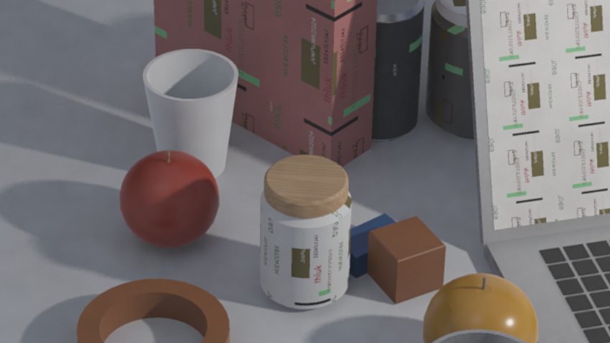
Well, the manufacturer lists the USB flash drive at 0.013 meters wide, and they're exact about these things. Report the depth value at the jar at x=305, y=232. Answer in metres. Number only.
1.41
